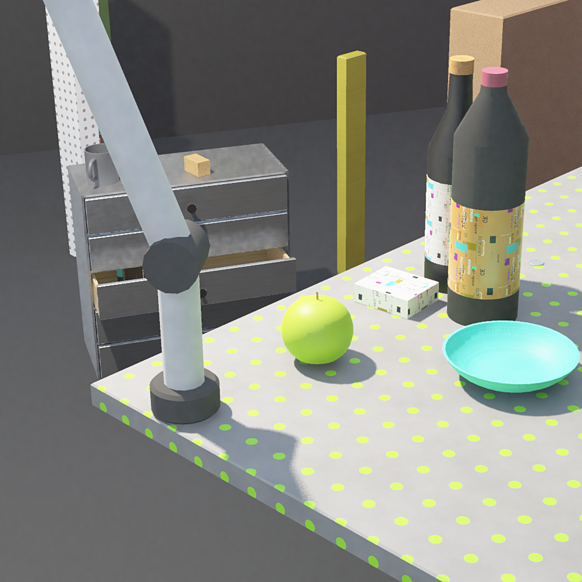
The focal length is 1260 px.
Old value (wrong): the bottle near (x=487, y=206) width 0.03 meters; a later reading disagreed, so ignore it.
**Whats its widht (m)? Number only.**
0.09

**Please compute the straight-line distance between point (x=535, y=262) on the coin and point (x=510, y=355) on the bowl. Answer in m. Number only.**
0.28

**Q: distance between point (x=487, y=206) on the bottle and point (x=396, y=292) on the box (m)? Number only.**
0.17

